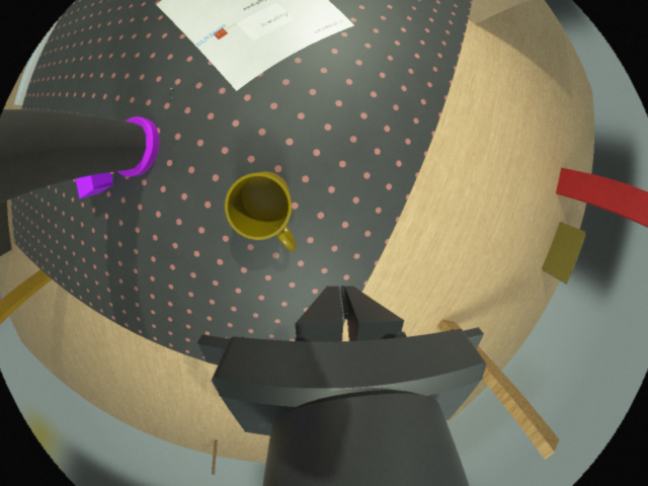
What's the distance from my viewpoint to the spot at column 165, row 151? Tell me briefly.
Somewhere near 0.232 meters.
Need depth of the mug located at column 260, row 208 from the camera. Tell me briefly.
That's 0.285 meters.
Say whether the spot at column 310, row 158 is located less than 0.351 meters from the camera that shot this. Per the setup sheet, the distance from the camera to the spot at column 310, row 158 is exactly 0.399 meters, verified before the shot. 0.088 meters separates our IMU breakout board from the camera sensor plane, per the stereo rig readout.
No
